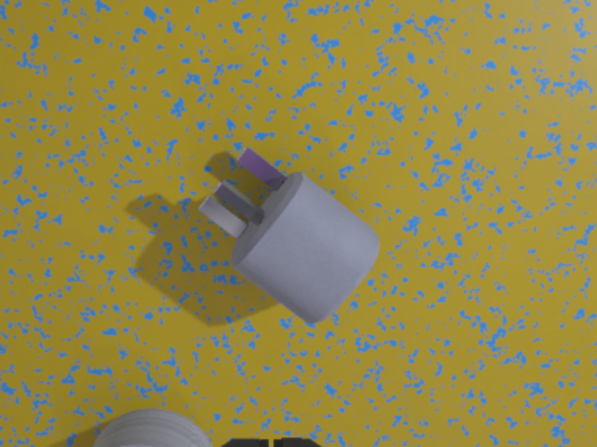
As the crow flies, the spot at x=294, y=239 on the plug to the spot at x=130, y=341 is 8.9 cm.
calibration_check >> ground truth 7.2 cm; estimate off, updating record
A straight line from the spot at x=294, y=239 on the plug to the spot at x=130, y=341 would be 7.2 cm long.
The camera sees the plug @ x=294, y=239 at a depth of 13.2 cm.
